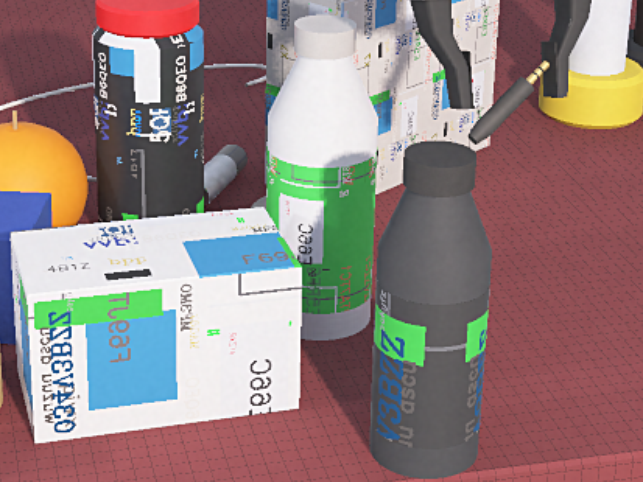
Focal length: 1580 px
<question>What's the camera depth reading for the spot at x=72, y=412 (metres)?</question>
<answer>Roughly 0.7 m from the viewpoint.</answer>
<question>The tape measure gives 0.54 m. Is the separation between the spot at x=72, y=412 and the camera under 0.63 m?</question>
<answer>Yes</answer>
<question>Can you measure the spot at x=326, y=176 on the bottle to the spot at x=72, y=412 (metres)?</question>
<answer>0.13 m</answer>
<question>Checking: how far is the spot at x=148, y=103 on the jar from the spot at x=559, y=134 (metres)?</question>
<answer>0.26 m</answer>
